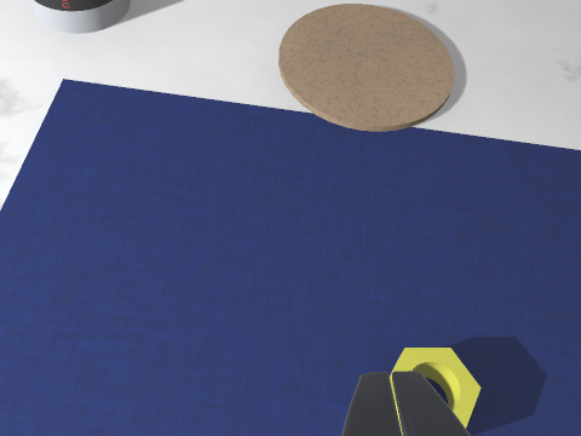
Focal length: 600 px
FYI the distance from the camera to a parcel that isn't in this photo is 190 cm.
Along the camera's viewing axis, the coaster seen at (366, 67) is 34 cm out.
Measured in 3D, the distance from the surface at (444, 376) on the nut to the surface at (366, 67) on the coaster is 18 cm.
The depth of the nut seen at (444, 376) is 23 cm.
